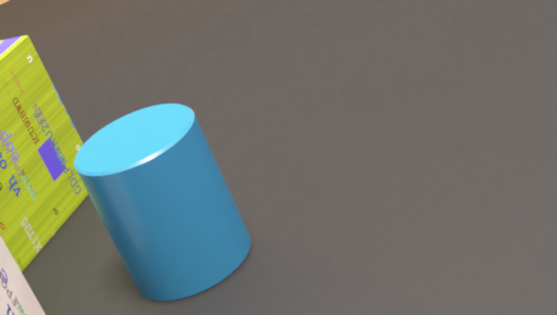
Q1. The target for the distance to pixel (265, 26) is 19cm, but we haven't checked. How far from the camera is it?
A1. 78cm.

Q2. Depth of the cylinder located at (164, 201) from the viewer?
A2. 49cm.

